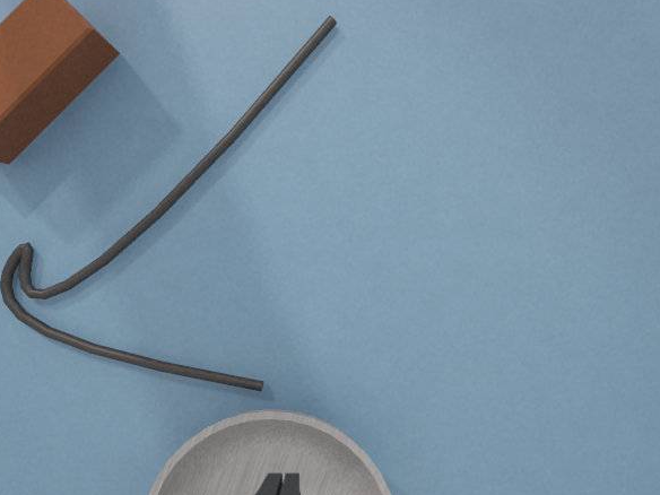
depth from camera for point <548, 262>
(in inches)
8.6
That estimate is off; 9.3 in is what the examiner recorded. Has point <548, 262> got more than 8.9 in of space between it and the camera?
yes
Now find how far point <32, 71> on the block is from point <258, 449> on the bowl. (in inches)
7.4
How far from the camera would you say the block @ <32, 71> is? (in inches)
8.1
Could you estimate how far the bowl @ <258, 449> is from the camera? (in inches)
9.1
